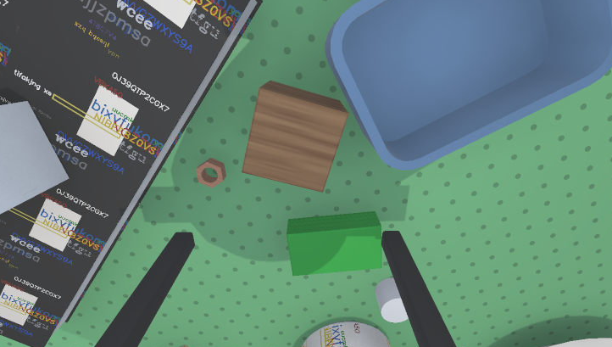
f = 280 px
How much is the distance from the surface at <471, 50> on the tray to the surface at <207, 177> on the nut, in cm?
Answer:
The segment joining the surface at <471, 50> on the tray and the surface at <207, 177> on the nut has a length of 14.5 cm.
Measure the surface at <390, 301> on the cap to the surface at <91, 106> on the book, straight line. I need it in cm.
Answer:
The distance from the surface at <390, 301> on the cap to the surface at <91, 106> on the book is 18.2 cm.
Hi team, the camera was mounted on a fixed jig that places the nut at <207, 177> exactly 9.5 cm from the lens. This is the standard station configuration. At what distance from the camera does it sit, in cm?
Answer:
Relative to the camera, the nut at <207, 177> sits at a depth of 9.5 cm.
